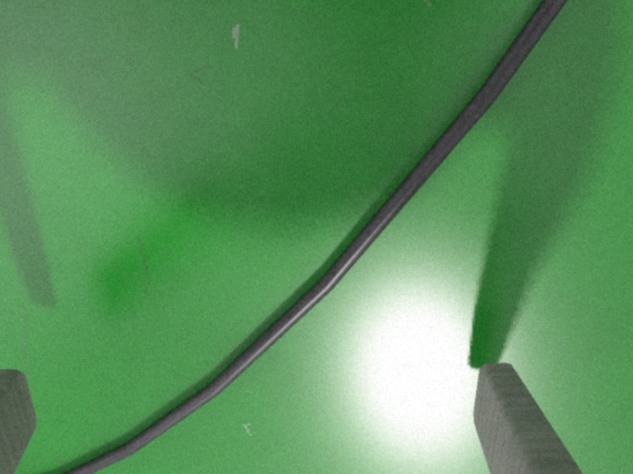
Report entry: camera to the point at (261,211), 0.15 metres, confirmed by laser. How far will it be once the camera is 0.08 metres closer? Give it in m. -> 0.07
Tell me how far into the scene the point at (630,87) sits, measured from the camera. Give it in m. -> 0.13
